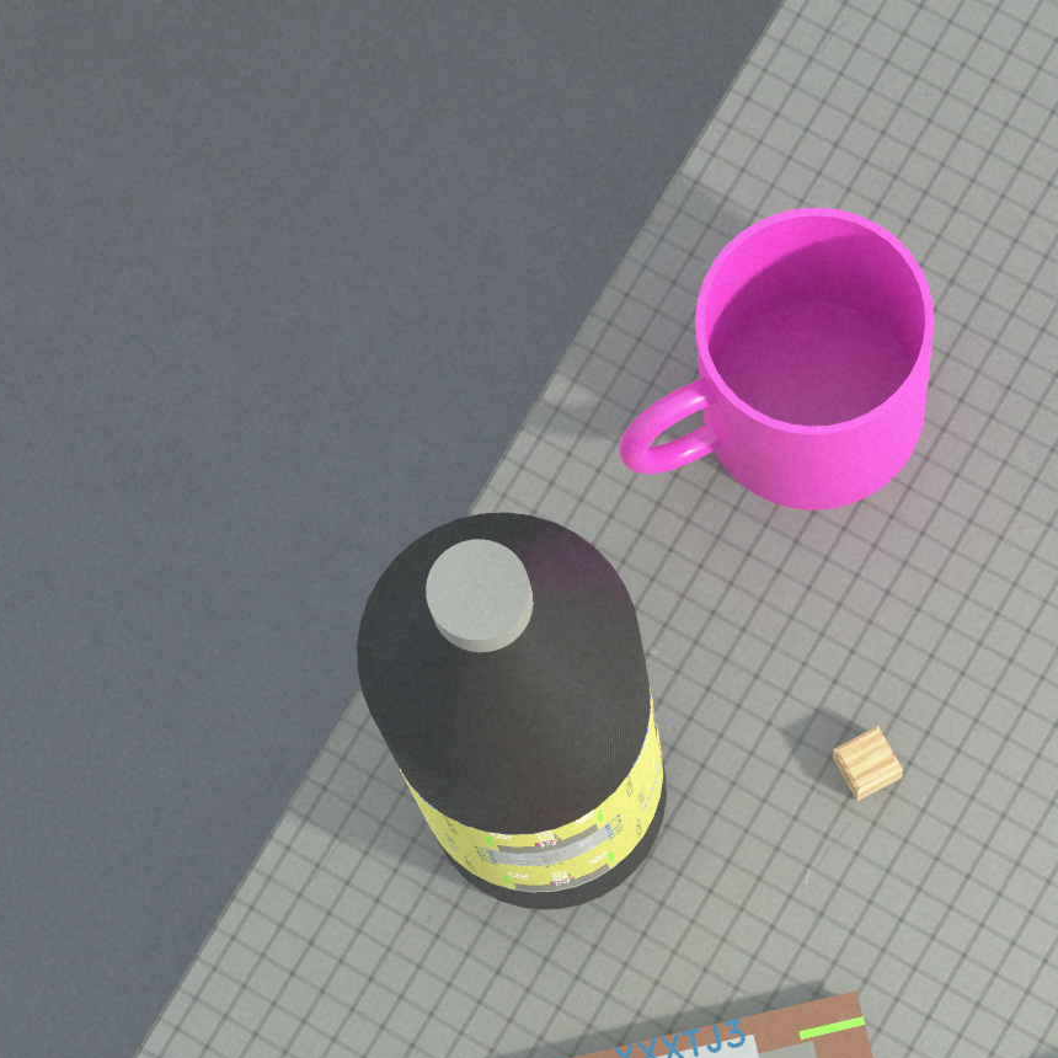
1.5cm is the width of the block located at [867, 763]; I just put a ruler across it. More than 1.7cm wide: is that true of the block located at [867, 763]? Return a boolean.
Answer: false
